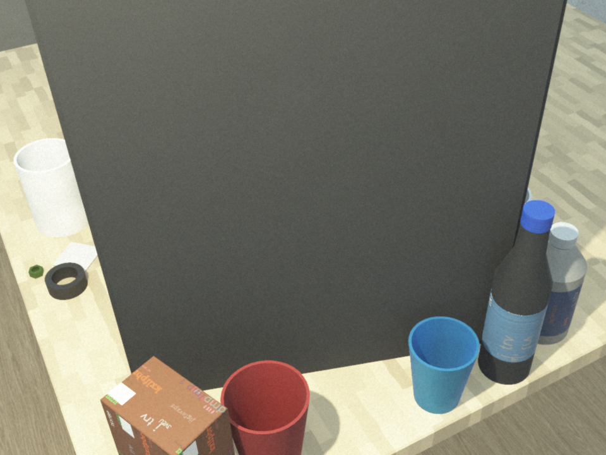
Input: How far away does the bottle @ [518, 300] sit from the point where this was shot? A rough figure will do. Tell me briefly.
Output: 75 centimeters from the camera.
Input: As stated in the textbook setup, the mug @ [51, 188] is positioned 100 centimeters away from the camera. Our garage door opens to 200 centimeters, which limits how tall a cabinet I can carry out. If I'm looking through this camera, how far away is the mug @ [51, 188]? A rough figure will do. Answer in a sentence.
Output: The camera is 100 centimeters from the mug @ [51, 188].
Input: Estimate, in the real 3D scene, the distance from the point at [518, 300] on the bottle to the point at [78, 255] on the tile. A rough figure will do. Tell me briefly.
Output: Straight line: 58 centimeters.
